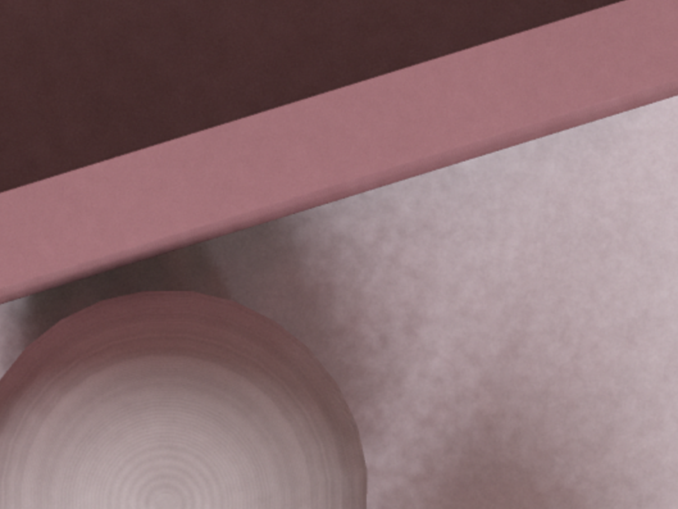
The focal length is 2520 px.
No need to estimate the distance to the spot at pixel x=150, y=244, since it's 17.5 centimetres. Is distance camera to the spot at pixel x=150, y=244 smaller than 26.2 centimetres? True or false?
True.
